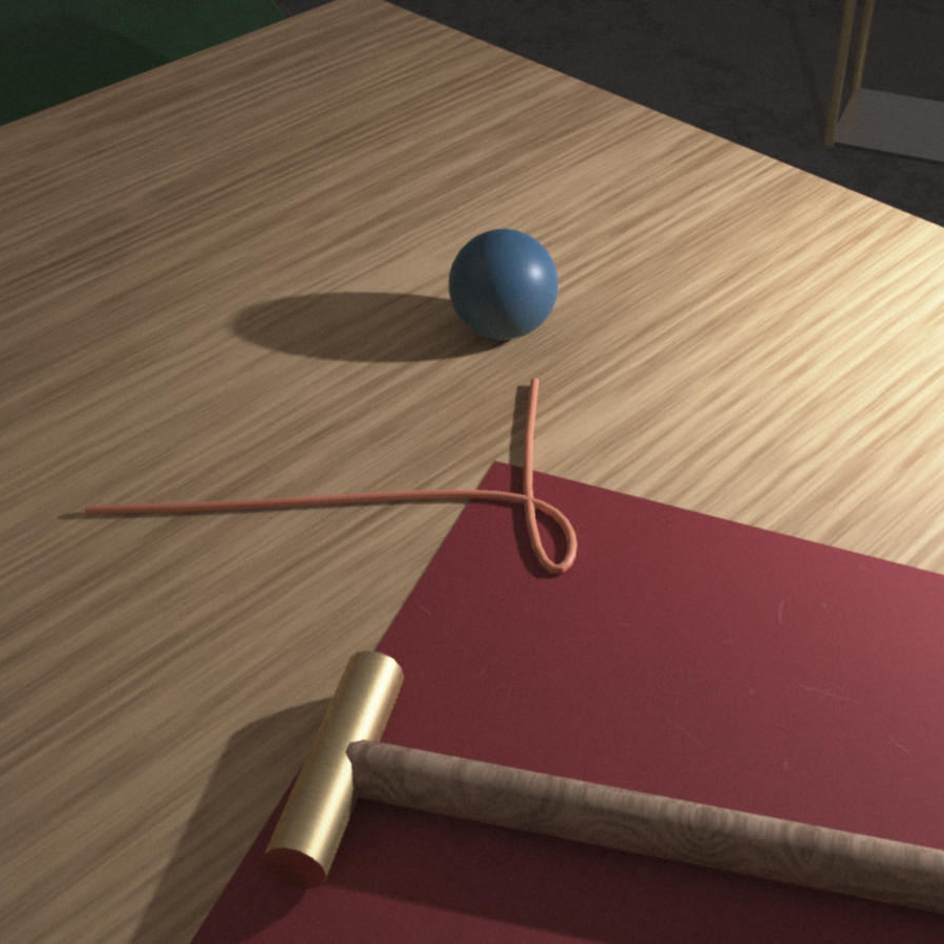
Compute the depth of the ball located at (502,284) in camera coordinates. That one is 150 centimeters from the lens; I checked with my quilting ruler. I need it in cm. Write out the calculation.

Distance = 150.0 cm (given)
Answer: 150.0 cm
